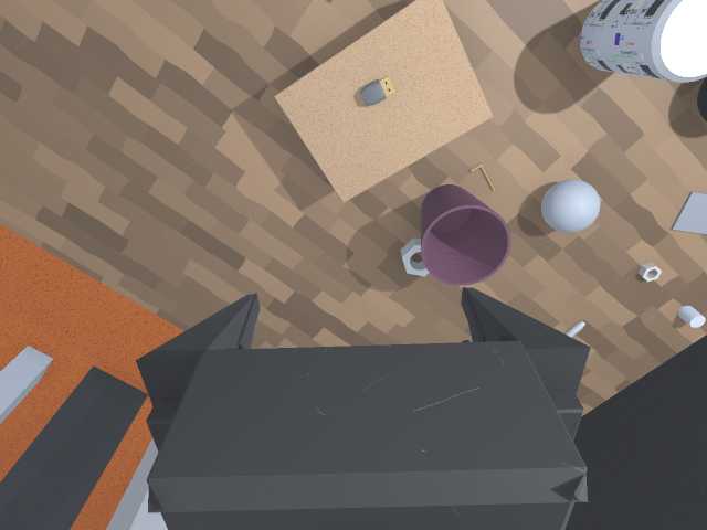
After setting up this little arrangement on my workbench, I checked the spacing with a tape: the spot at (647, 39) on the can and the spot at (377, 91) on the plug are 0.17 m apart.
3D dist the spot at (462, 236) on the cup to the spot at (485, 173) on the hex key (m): 0.061
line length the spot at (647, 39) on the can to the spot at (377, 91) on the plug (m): 0.17
